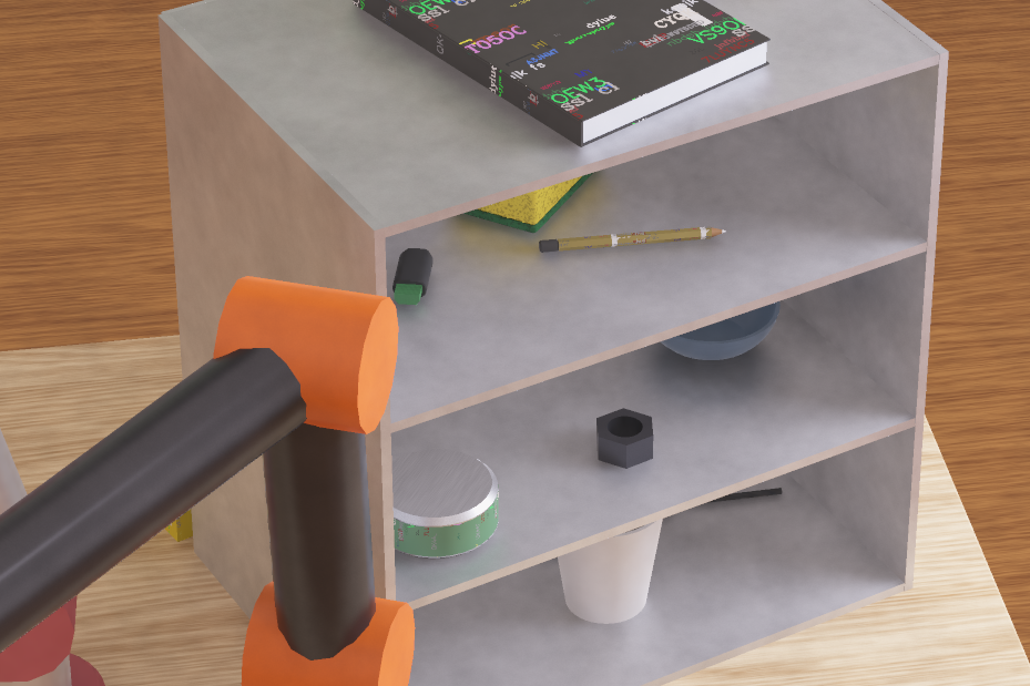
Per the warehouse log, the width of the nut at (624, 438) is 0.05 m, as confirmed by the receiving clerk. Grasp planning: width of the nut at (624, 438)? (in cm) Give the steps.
Physical size ≈ 5.0 cm (as stated)
There's nothing to calculate: the width is 5.0 cm.
